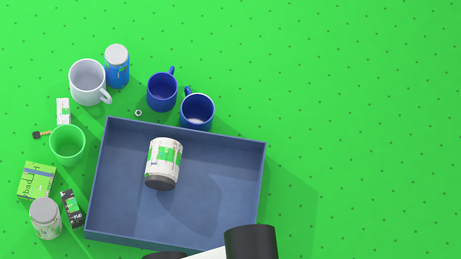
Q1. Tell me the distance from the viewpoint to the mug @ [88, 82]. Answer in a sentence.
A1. In camera coordinates, the mug @ [88, 82] has a depth of 2.44 m.

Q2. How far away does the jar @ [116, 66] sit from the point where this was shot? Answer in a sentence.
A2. The distance from the camera to the jar @ [116, 66] is 2.32 m.

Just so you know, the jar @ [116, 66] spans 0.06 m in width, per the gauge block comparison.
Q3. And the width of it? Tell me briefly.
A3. Edge to edge, the jar @ [116, 66] spans 0.06 m.

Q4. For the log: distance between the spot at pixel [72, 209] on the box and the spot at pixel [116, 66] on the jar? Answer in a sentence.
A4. From the spot at pixel [72, 209] on the box to the spot at pixel [116, 66] on the jar it is 0.36 m.

